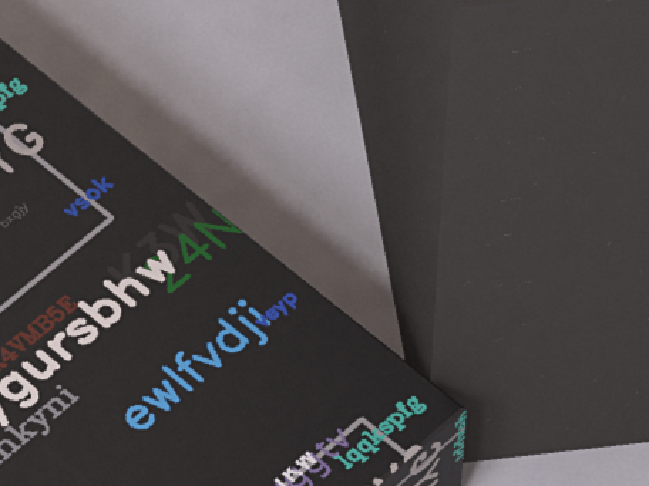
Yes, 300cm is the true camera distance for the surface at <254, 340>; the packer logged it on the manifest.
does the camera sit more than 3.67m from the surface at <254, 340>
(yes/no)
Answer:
no
